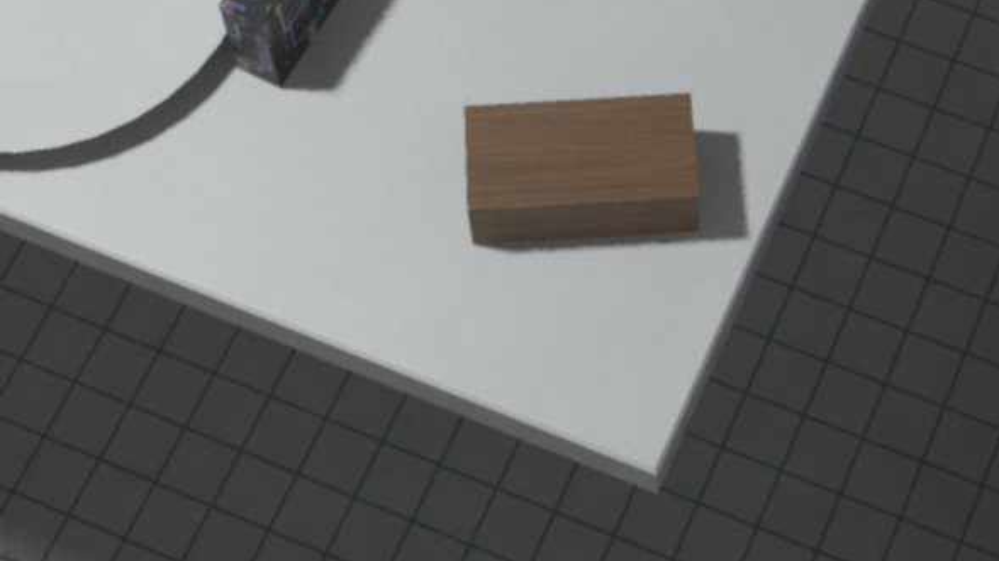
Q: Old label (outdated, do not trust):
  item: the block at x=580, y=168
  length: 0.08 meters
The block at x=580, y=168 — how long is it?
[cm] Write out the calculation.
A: Distance ~ 138.8 cm
Endpoints: (466, 175), (695, 162)
Size in pixels = sqrt((695 - 466)**2 + (175 - 162)**2) = 229 px
Focal length ~ 2730 px
Physical size = distance * size in pixels / focal length = 138.8 * 229 / 2730 = 11.6 cm
